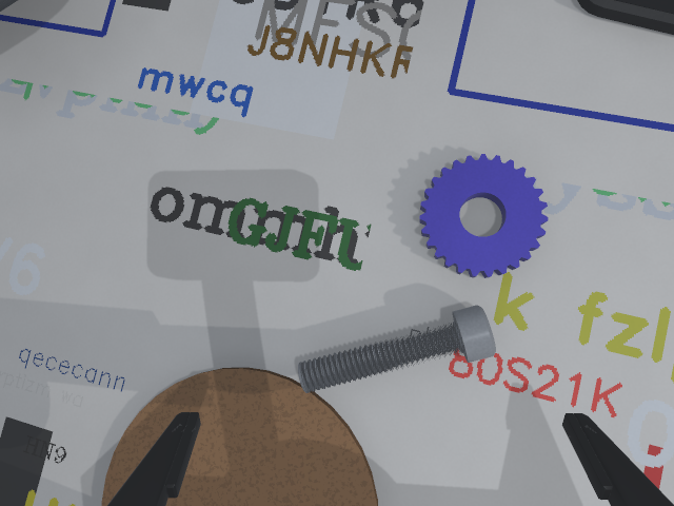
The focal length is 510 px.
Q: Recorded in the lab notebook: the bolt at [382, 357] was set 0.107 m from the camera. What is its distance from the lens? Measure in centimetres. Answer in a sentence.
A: Seen from the camera, the bolt at [382, 357] lies at a depth of 10.7 centimeters.
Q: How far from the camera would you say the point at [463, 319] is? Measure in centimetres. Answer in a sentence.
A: The point at [463, 319] sits 10.3 centimeters from the camera.
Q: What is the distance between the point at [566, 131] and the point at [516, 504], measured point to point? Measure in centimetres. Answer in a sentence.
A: The point at [566, 131] and the point at [516, 504] are 8.2 centimeters apart.
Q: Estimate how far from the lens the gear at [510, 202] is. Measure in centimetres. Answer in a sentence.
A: The gear at [510, 202] has a depth from the camera of 10.9 centimeters.
